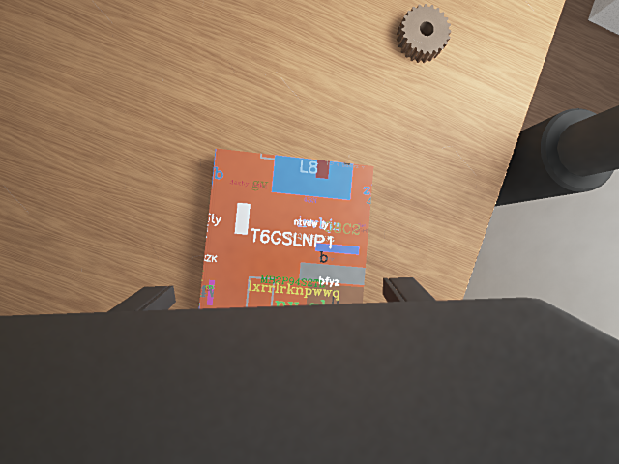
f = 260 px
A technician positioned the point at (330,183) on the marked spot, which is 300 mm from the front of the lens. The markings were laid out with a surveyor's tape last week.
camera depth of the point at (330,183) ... 300 mm
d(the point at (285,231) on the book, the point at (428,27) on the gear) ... 314 mm
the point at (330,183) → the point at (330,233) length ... 57 mm
